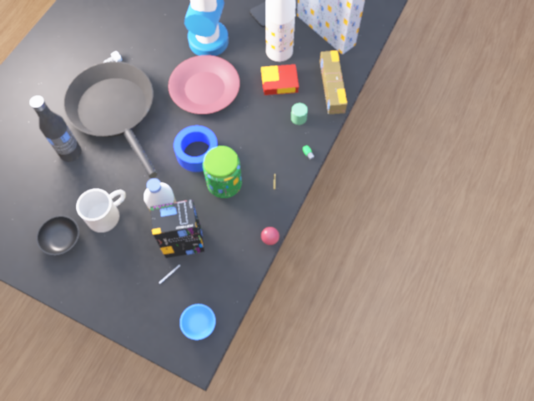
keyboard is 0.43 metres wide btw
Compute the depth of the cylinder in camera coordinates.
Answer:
1.45 metres
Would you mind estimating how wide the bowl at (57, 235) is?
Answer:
0.1 metres
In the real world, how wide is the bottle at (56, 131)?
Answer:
0.06 metres
